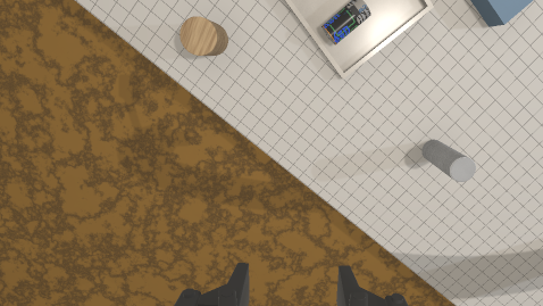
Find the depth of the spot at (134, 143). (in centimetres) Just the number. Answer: 118
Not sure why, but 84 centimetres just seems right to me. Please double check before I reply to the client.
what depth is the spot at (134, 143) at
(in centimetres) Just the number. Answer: 118
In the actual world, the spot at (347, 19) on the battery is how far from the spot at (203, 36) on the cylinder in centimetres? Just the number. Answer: 15
